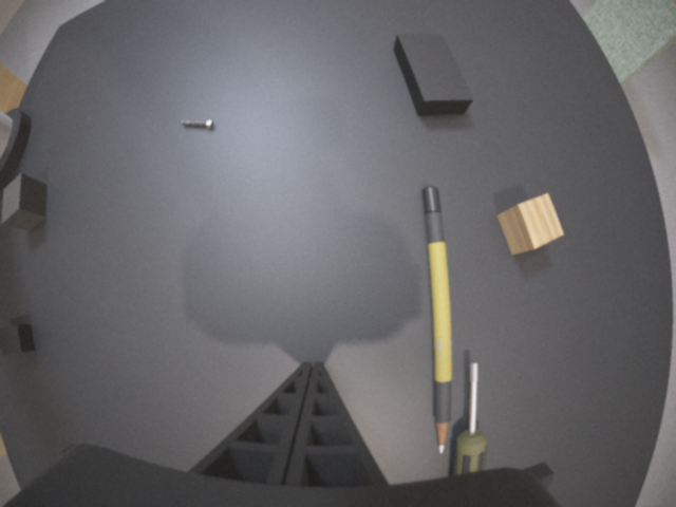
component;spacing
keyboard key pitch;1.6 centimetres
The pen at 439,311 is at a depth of 14.5 centimetres.
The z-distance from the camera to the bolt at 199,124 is 16.3 centimetres.
